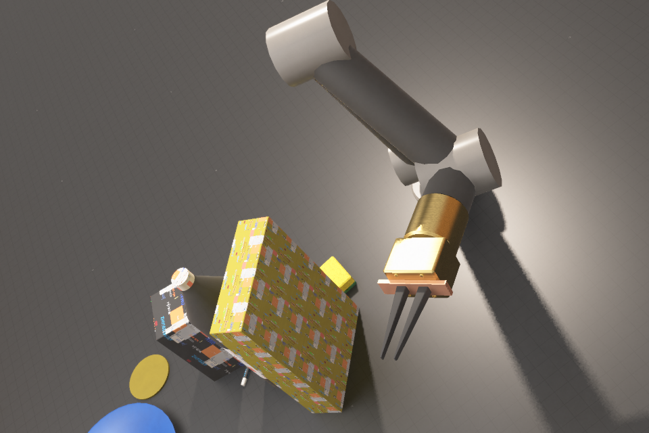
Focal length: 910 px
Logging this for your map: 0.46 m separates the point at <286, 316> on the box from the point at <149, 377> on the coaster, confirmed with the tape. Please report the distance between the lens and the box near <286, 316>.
1.32 m
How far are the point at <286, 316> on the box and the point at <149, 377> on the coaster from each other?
0.46 m
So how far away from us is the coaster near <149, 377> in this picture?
1.67 m
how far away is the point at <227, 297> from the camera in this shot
1.27 m
